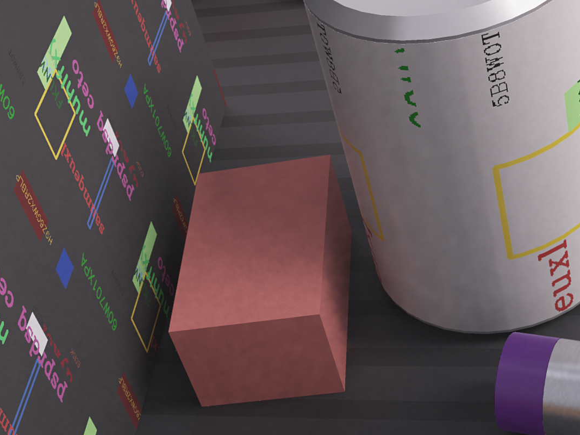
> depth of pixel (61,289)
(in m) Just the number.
0.316
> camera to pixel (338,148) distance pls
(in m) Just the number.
0.433
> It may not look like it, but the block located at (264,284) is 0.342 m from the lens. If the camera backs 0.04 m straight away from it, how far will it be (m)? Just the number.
0.382
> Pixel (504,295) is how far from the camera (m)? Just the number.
0.336
